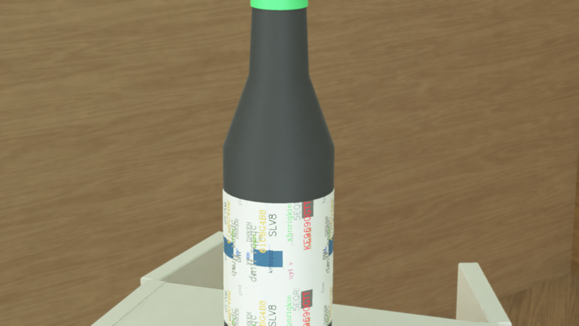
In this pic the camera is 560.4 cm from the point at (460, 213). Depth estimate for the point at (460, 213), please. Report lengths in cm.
560.4 cm.

